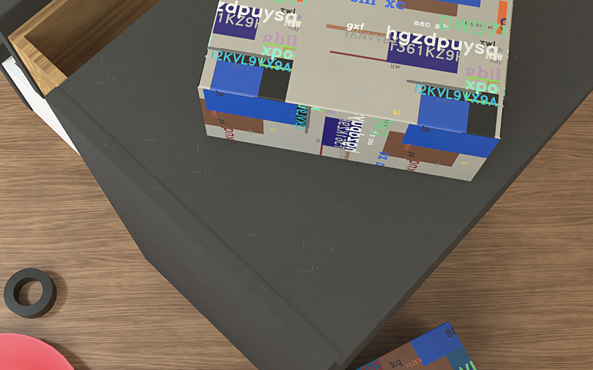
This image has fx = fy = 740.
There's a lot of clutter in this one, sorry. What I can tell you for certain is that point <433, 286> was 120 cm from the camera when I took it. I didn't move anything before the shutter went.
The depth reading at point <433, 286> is 120 cm.
